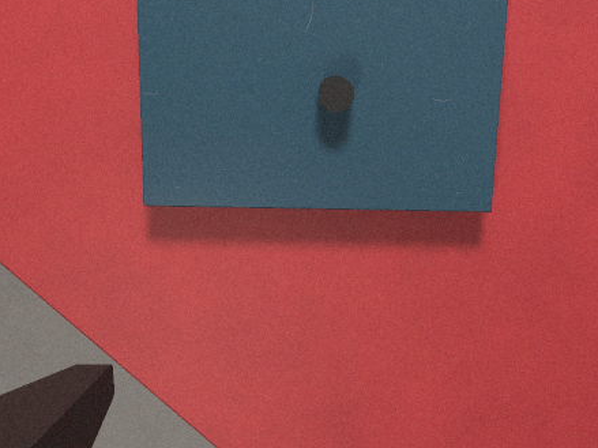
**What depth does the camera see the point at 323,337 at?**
17.7 in

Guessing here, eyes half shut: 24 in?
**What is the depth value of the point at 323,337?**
17.7 in

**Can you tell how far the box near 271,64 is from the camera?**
15.3 in

